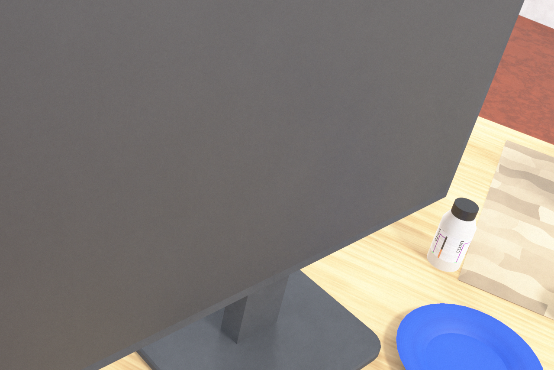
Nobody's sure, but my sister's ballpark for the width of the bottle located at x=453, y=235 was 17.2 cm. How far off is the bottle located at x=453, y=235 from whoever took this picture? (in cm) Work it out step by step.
Physical size ≈ 4.2 cm
Edge pixels: (438, 227), (470, 241)
Size in the image = √((470 - 438)² + (241 - 227)²) = 35 px
Focal length ≈ 720 px
Depth = focal length × physical size / size in the image = 720 × 4.2 / 35 = 86.4 cm
